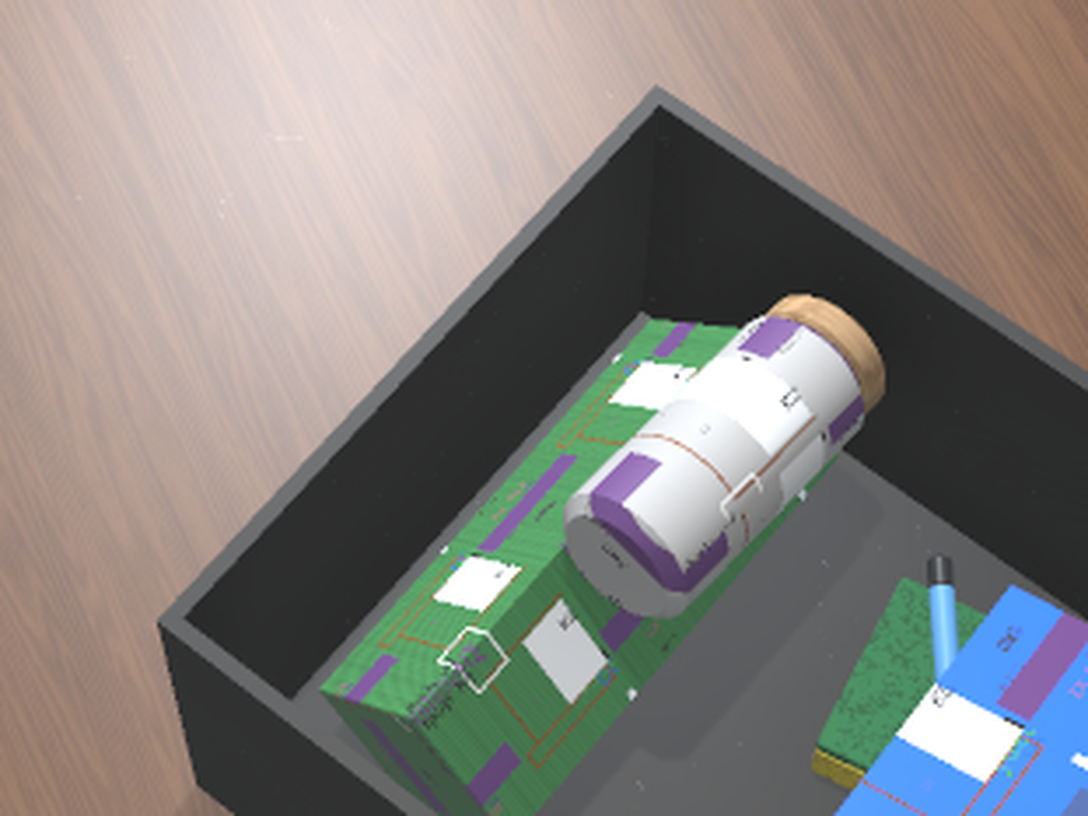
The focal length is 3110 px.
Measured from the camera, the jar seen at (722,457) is 1187 mm away.
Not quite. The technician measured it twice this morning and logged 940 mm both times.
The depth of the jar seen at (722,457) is 940 mm.
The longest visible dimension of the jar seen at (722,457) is 117 mm.
